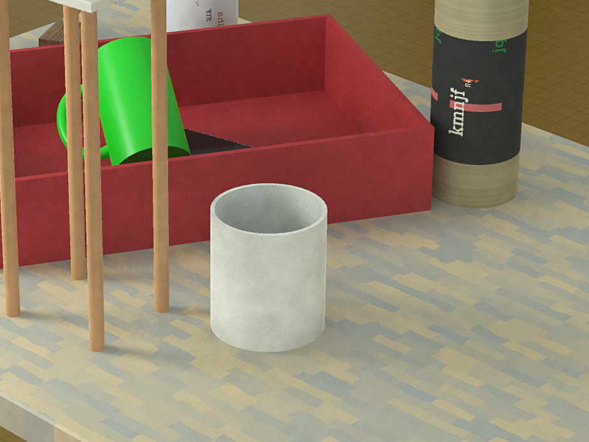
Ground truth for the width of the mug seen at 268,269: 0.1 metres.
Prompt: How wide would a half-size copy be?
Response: 0.05 metres

